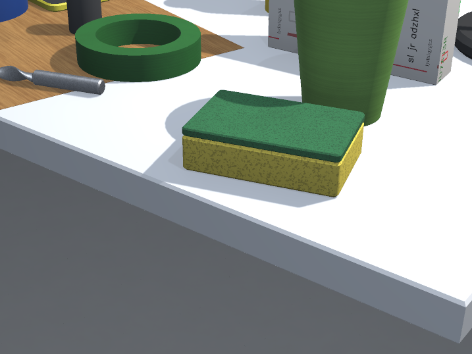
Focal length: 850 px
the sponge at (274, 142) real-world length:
125mm
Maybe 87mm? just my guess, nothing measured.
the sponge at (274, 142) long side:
125mm
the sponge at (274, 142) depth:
563mm
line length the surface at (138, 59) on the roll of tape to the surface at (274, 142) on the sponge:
207mm
